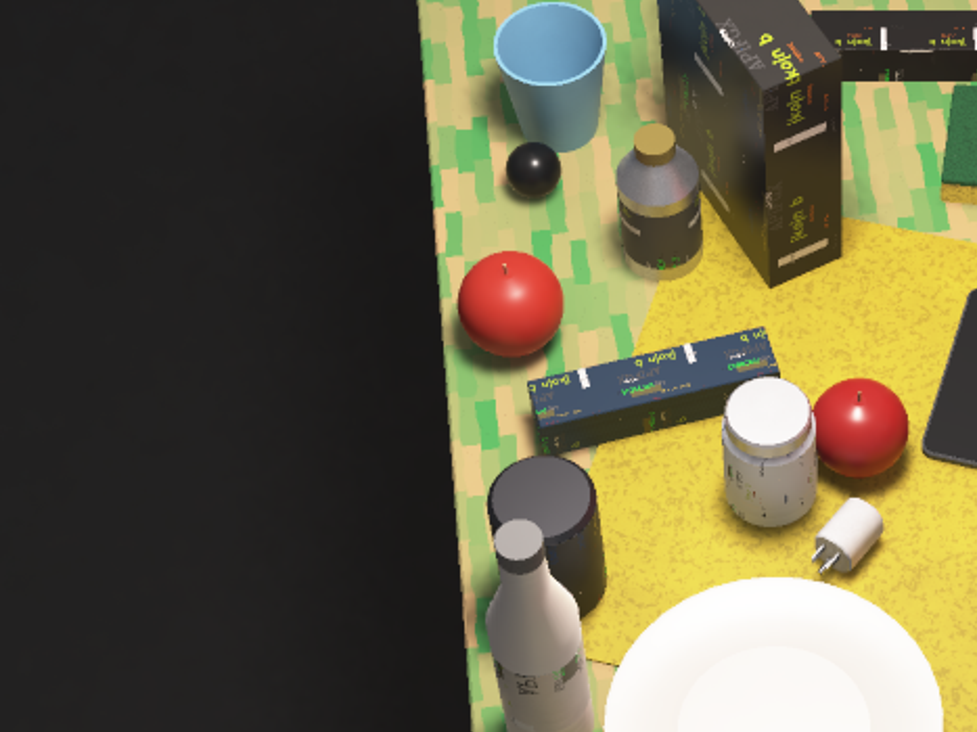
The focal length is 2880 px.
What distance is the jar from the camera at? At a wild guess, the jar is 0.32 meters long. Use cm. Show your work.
Actual size ≈ 10.9 cm
Edges: (766, 377), (771, 525)
Size in pixels = sqrt((771 - 766)^2 + (525 - 377)^2) = 148 px
Depth = focal length * actual size / size in pixels = 2880 * 10.9 / 148 = 212.1 cm
